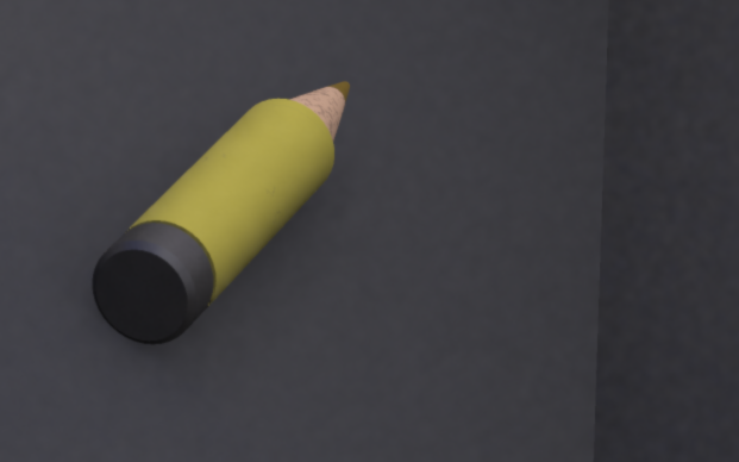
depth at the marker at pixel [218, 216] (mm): 628
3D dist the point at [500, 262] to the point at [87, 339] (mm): 99
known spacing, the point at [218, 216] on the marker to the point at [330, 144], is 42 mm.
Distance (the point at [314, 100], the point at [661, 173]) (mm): 65
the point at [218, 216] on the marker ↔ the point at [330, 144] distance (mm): 42
